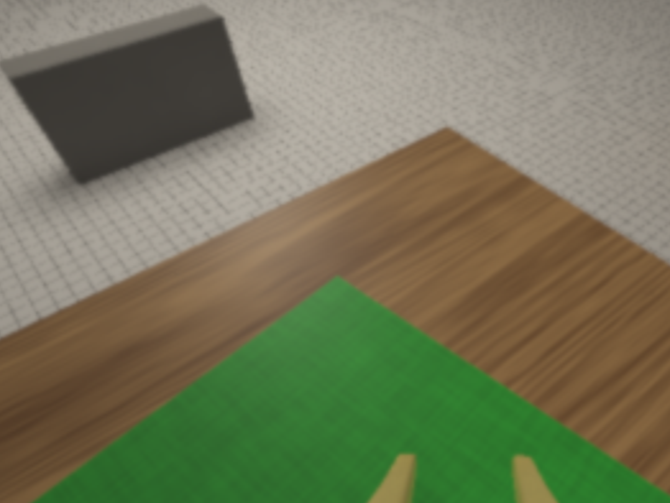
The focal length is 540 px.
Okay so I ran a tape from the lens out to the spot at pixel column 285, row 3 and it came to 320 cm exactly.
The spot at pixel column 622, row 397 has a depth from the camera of 24.8 cm.
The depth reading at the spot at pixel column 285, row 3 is 320 cm.
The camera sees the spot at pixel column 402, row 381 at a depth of 28.1 cm.
